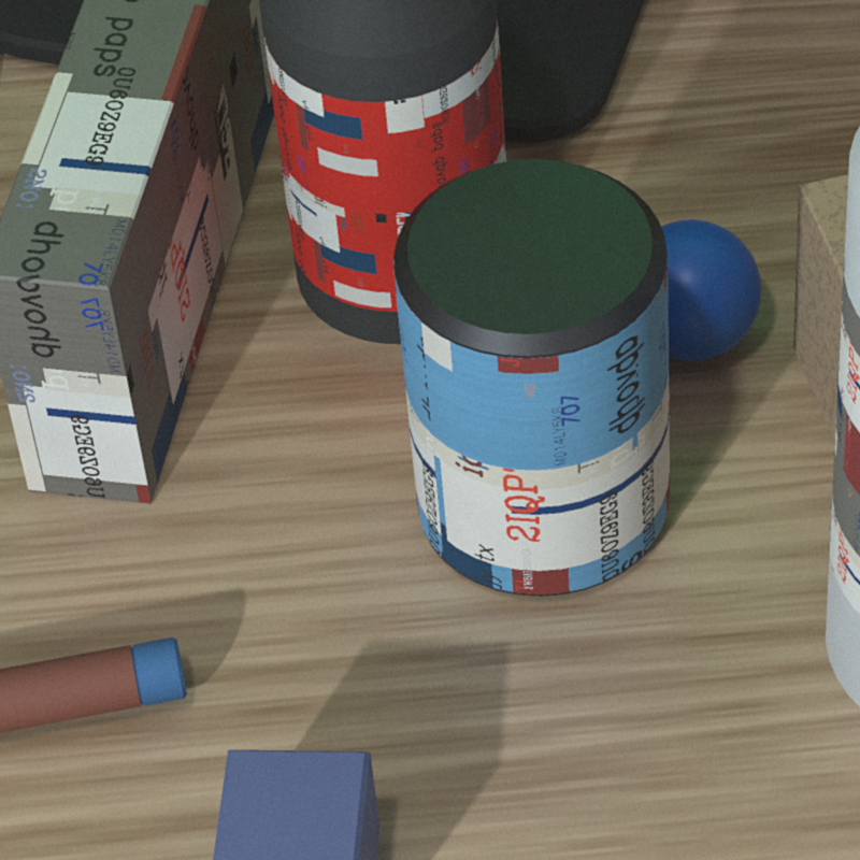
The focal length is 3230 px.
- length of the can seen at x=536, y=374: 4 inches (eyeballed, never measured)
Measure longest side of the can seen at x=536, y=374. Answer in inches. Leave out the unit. 5
